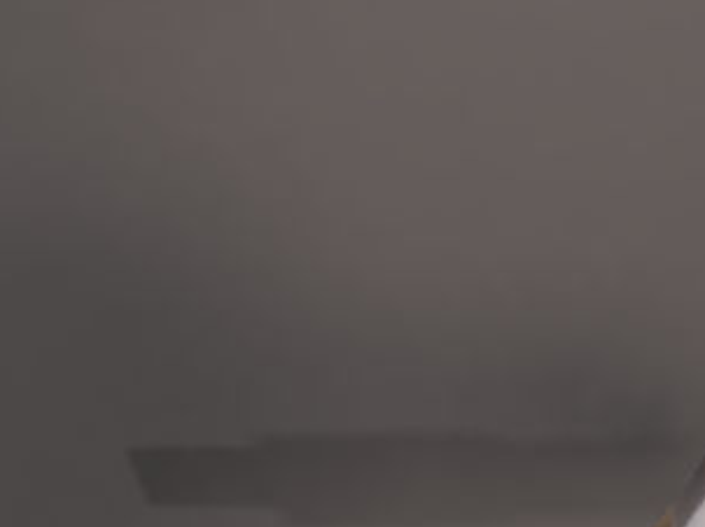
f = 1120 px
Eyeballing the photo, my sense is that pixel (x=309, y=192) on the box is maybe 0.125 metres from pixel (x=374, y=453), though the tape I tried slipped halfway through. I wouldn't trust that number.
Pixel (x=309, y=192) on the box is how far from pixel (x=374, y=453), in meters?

0.039 metres

